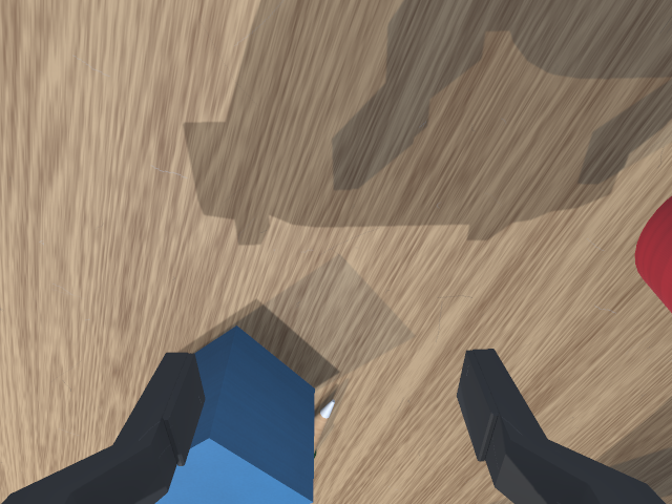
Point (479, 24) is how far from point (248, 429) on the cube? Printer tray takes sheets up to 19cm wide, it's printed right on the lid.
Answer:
Somewhere around 14.3cm.
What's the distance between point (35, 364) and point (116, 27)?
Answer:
It comes to 14.4cm.
